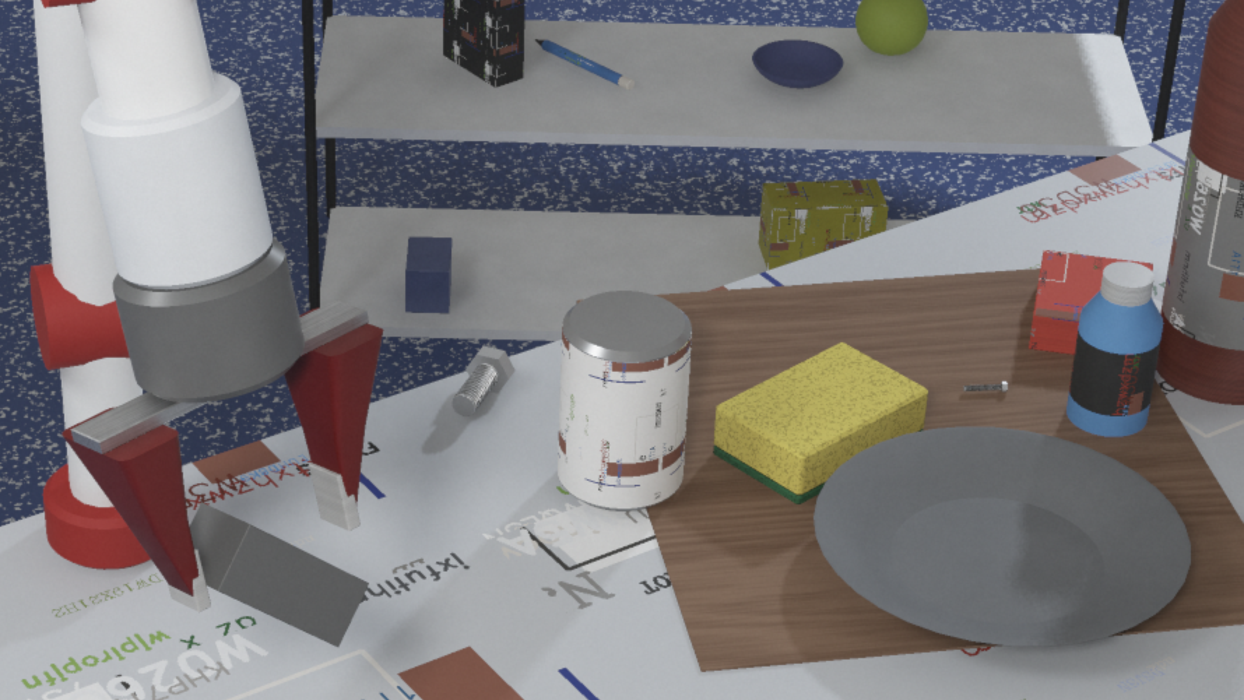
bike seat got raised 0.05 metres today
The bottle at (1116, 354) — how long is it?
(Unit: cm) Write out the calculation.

Depth ≈ 179.9 cm
Endpoints: (1102, 435), (1131, 263)
Apparent span = √((1131 - 1102)² + (435 - 263)²) = 174 px
Focal length ≈ 3000 px
True span = depth × apparent span / focal length = 179.9 × 174 / 3000 = 10.4 cm
